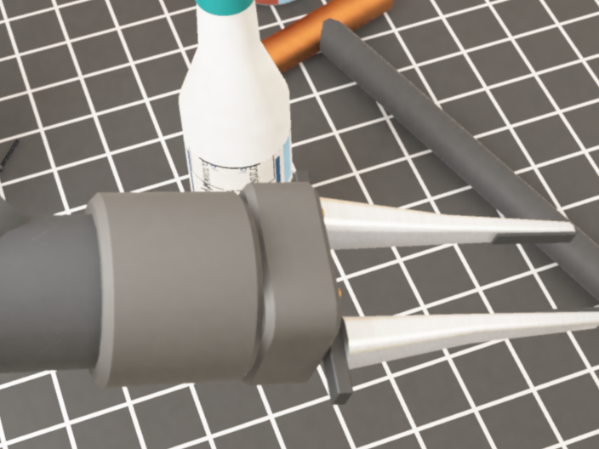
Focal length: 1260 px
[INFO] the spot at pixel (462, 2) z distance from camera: 92 cm
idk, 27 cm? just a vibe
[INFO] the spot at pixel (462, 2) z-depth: 92 cm
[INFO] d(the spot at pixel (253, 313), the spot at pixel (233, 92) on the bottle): 23 cm
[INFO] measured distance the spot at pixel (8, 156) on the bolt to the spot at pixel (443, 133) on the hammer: 29 cm
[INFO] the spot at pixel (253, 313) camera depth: 44 cm
